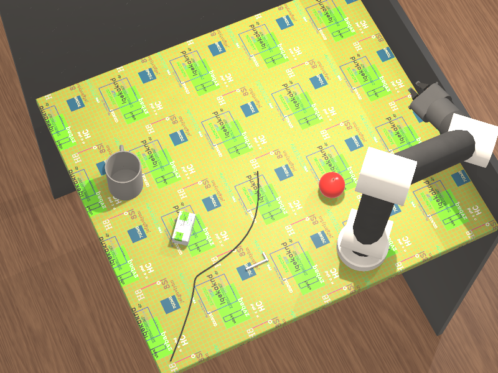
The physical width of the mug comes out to 0.09 m.
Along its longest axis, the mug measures 0.14 m.
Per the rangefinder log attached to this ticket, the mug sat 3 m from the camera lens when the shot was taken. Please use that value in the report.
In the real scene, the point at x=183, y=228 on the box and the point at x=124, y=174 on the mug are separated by 0.23 m, point to point.
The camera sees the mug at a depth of 3 m.
